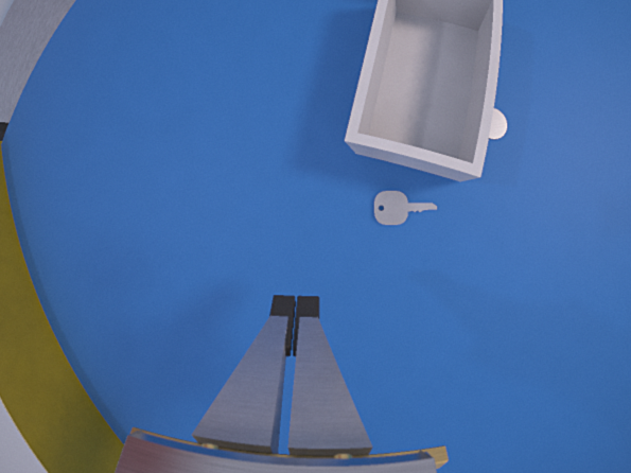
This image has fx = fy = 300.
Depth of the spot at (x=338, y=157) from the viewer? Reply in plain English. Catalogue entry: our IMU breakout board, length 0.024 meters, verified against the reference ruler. Maybe 0.201 meters.
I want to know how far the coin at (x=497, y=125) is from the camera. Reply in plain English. The camera is 0.167 meters from the coin at (x=497, y=125).
